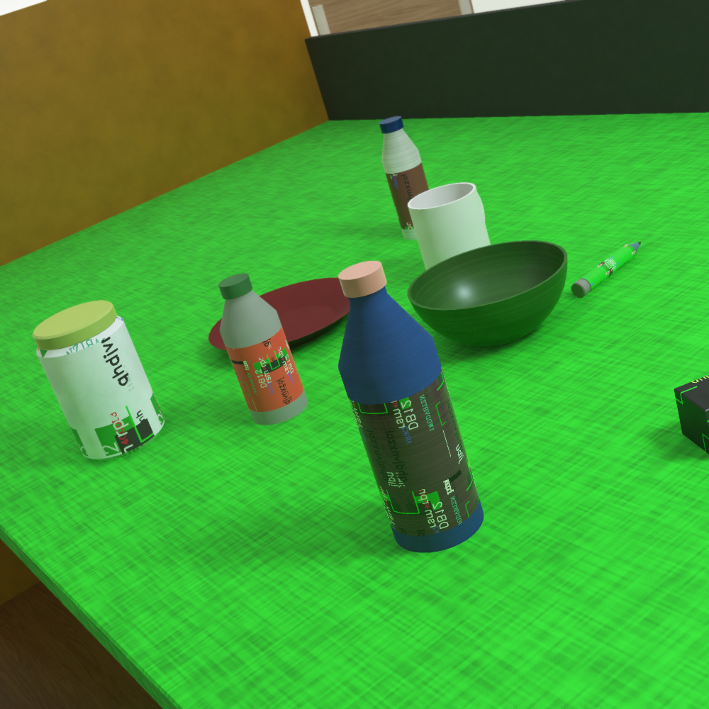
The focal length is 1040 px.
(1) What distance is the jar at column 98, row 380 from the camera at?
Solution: approx. 1.003 metres
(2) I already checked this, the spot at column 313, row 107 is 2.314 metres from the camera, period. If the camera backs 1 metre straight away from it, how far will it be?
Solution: 3.314 metres
